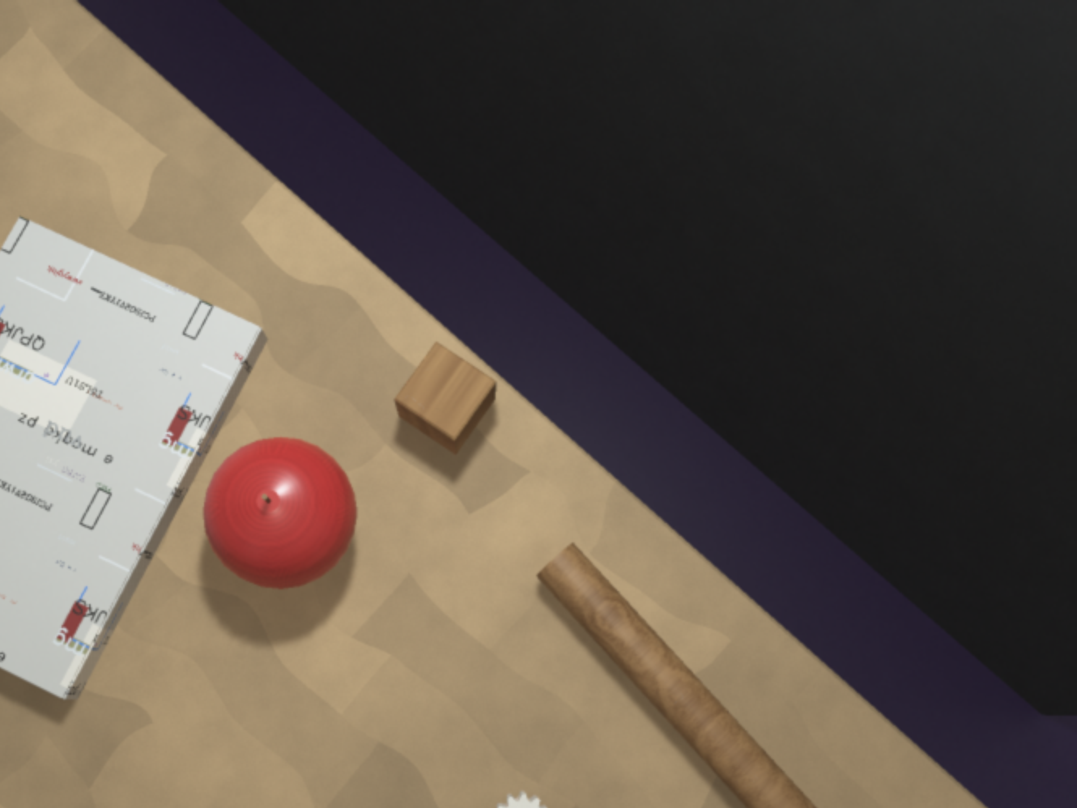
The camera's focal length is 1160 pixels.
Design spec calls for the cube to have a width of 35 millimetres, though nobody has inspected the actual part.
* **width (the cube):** 39 millimetres.
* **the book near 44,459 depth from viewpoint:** 579 millimetres.
